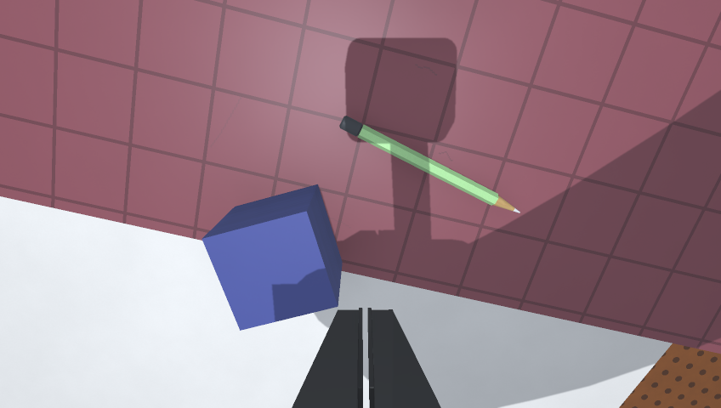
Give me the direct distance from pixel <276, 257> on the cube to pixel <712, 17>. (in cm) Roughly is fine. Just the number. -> 25
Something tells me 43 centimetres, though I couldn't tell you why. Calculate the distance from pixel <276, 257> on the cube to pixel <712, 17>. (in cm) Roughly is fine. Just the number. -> 25
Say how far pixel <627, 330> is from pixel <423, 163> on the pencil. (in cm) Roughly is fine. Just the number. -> 17
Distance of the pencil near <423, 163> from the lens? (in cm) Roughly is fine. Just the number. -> 22
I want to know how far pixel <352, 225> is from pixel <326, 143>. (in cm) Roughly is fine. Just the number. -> 5
